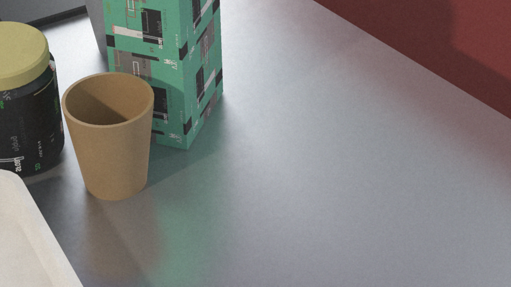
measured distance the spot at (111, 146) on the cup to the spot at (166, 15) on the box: 10.7 centimetres.
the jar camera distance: 99.4 centimetres.
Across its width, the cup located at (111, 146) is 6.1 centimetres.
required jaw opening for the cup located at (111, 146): 6.1 centimetres.
